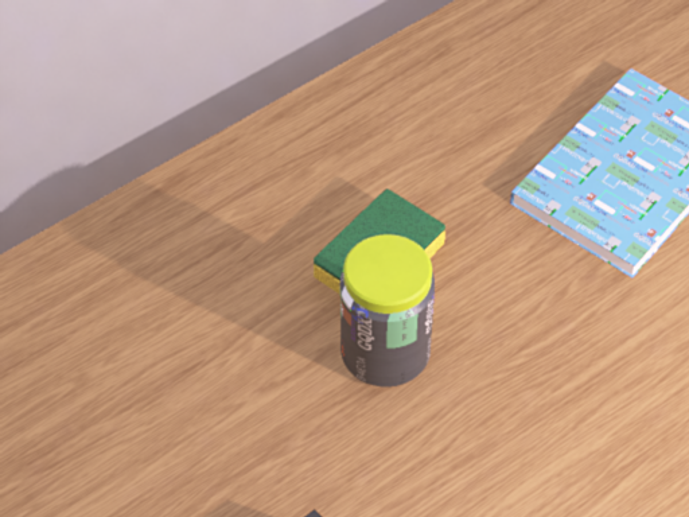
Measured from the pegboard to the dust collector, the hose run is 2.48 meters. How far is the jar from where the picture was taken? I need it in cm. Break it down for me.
Real span: about 7.3 cm
Opposite edges: (341, 310), (432, 310)
Span in the image = 432 - 341 = 91 px
Focal length: about 1680 px
Distance from the camera = focal length * real span / span in the image = 1680 * 7.3 / 91 = 134.8 cm
